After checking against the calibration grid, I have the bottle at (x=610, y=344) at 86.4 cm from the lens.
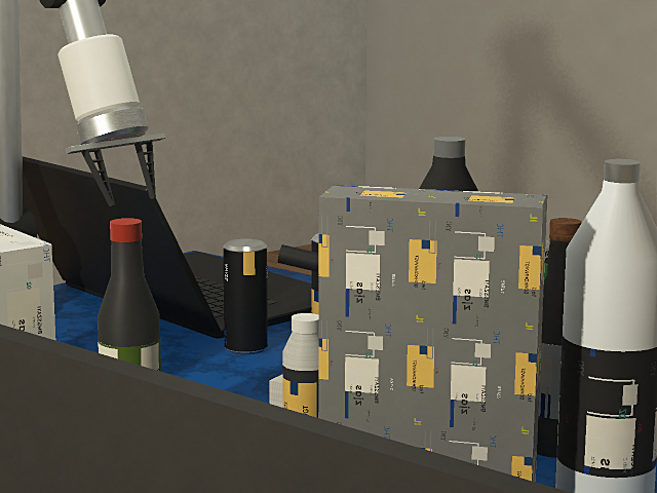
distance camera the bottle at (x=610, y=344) 86.4 cm.
